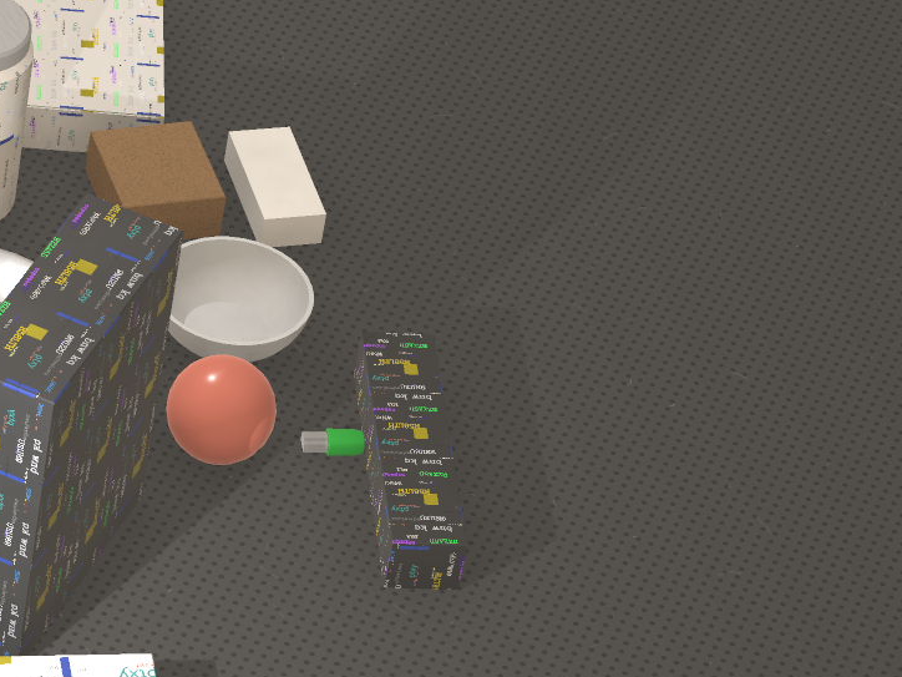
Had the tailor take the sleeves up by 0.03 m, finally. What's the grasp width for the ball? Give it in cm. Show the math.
Depth ≈ 327.9 cm
Edges: (182, 448), (260, 370)
Apparent span = sqrt((260 - 182)^2 + (448 - 370)^2) = 110 px
Focal length ≈ 5430 px
Real span = depth * apparent span / focal length = 327.9 * 110 / 5430 = 6.6 cm
